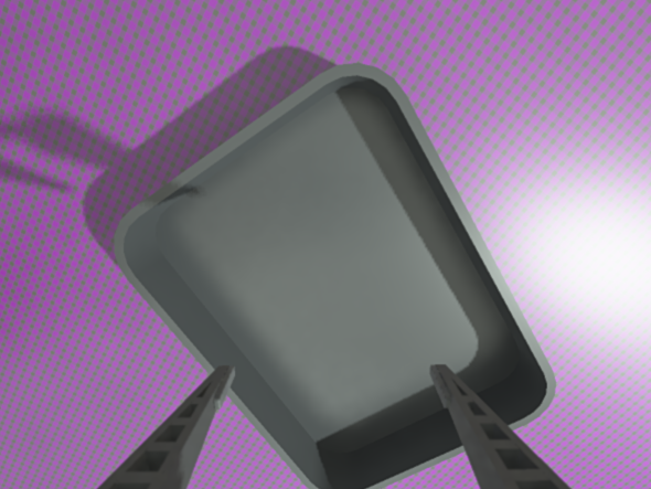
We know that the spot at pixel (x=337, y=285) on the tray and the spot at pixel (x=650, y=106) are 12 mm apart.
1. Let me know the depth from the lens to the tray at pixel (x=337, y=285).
289 mm
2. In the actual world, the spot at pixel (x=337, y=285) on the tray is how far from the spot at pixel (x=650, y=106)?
Roughly 269 mm. The 12 mm figure must have the wrong number or unit.
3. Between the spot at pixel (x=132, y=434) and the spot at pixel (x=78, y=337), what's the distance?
118 mm
